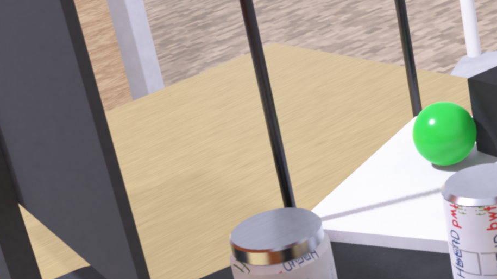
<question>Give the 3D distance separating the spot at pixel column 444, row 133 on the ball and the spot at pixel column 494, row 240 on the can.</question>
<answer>277 millimeters</answer>
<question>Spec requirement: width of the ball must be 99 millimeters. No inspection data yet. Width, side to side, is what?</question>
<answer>65 millimeters</answer>
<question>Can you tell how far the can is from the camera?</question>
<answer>868 millimeters</answer>
